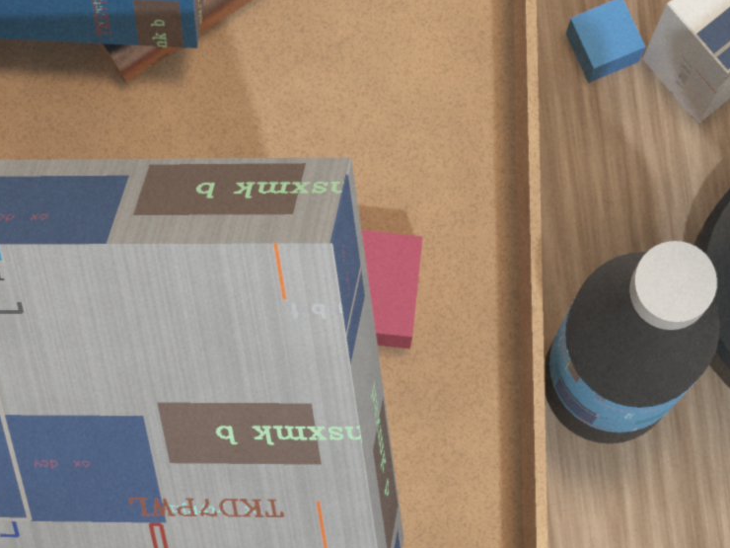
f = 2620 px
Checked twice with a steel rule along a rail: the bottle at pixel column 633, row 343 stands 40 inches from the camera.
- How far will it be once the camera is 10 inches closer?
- 30 inches.
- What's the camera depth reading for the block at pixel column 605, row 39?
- ~47.1 inches.
